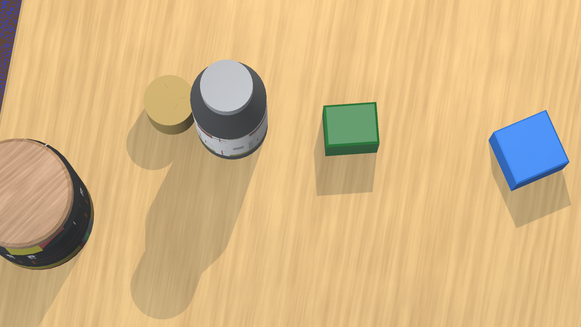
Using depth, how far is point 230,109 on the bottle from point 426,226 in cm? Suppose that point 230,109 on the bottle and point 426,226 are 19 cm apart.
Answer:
19 cm
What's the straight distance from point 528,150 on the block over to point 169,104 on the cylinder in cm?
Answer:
about 22.2 cm
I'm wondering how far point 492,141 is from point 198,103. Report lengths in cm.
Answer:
about 20.3 cm
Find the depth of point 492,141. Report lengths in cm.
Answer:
about 131.9 cm
